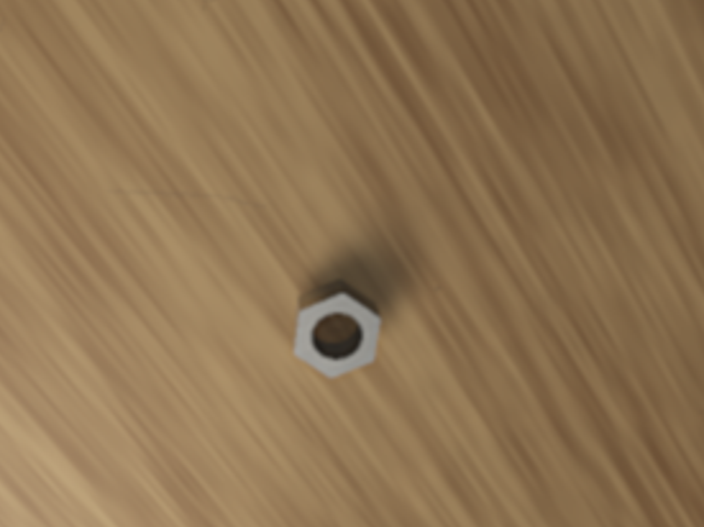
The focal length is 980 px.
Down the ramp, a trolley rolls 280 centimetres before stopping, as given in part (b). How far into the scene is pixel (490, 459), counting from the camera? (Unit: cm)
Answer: 26.2 centimetres
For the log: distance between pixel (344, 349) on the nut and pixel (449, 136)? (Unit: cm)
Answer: 5.6 centimetres
